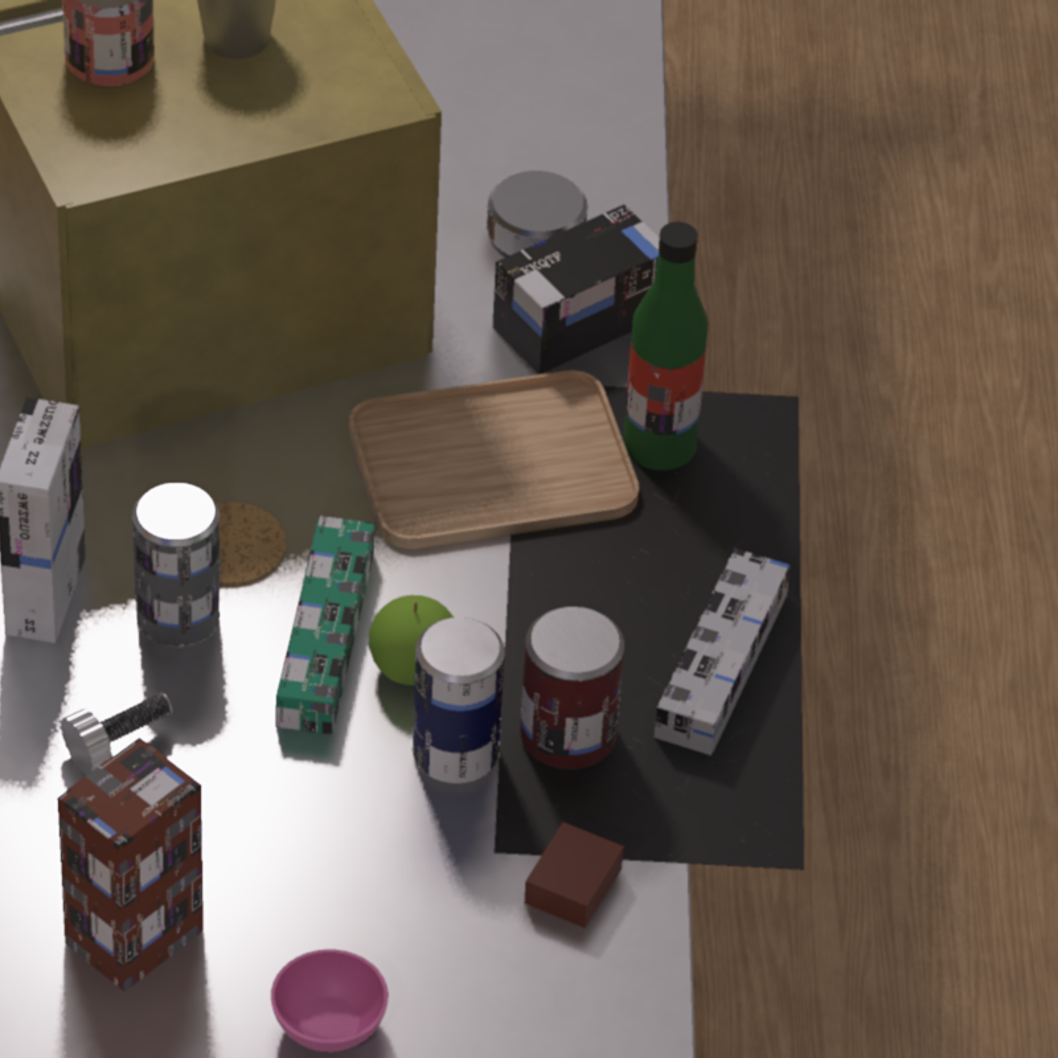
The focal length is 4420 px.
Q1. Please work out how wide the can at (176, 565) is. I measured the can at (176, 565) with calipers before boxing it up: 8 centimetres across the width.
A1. 8 centimetres.

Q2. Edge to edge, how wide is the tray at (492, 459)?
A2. Approx. 27 centimetres.

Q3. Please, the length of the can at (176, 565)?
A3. Approx. 16 centimetres.

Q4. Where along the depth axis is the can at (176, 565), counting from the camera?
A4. Approx. 417 centimetres.

